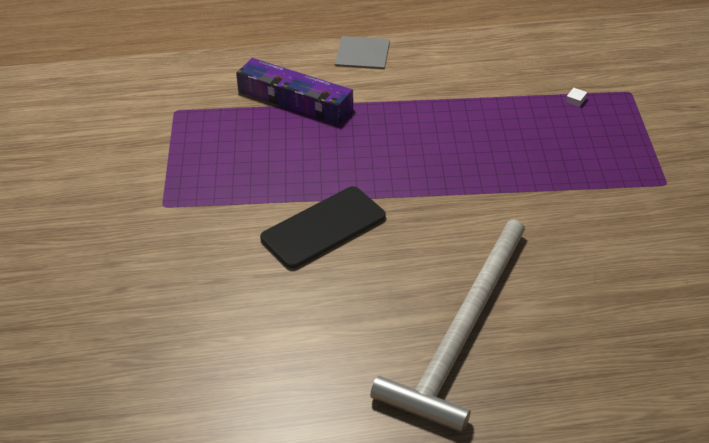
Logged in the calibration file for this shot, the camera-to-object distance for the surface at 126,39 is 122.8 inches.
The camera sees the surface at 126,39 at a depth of 122.8 inches.
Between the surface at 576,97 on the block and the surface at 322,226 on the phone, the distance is 18.1 inches.
